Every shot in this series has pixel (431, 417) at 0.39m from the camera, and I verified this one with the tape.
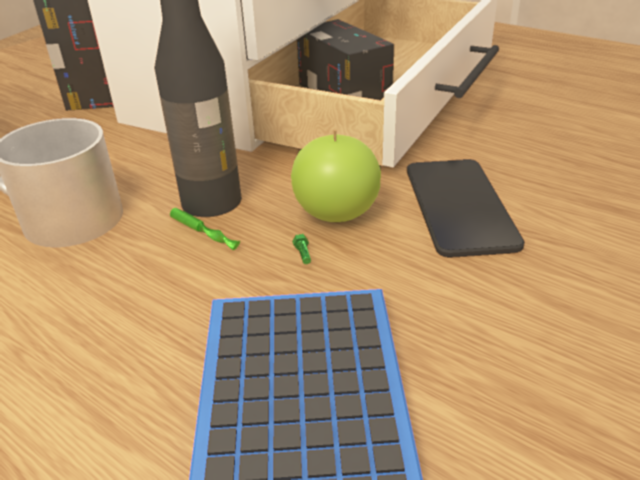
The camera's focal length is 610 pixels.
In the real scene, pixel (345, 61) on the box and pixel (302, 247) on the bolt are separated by 0.276m, point to point.
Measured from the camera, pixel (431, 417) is 0.39m away.
